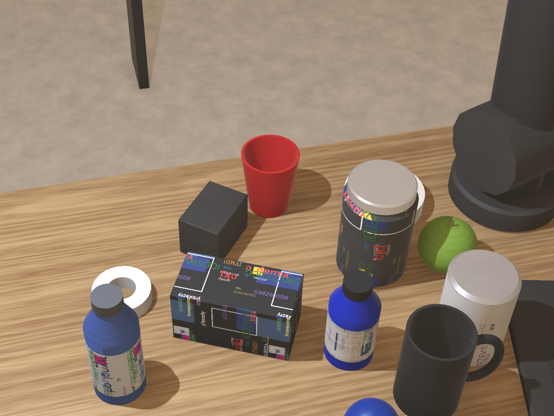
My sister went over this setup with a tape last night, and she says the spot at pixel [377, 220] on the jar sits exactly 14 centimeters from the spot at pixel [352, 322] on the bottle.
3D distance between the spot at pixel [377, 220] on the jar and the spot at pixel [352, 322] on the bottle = 14 centimeters
